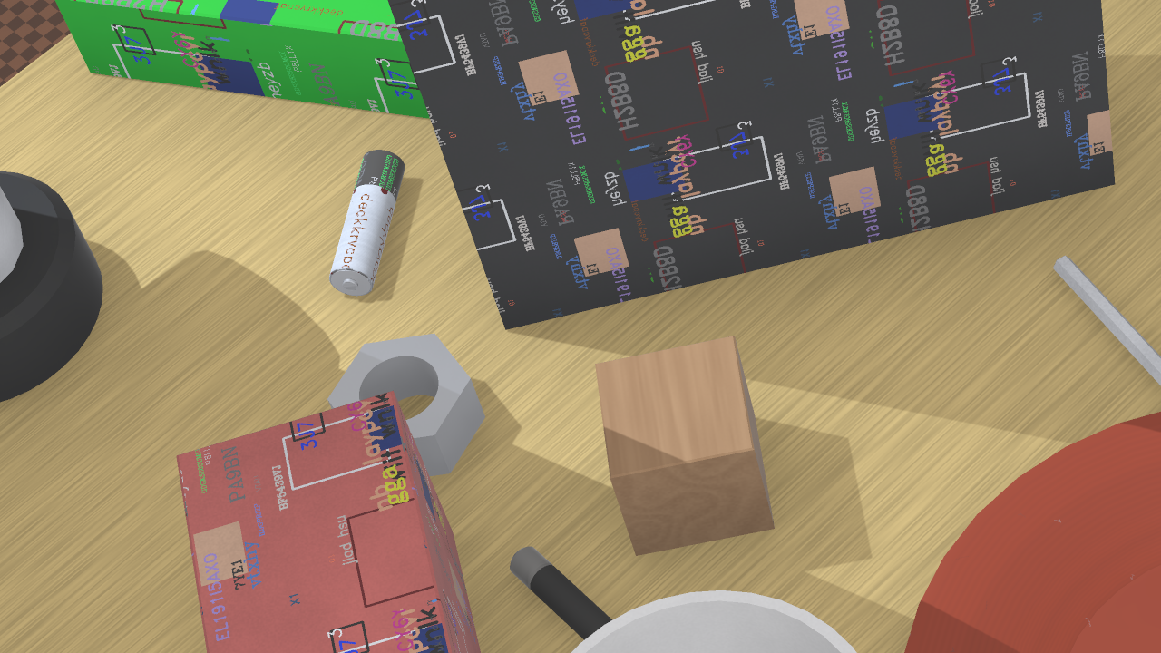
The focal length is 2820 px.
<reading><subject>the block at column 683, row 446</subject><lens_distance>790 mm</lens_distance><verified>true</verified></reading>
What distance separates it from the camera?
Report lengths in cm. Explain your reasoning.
Distance from the camera ≈ 79.0 cm (from the question)
There's nothing to calculate: the depth is 79.0 cm.
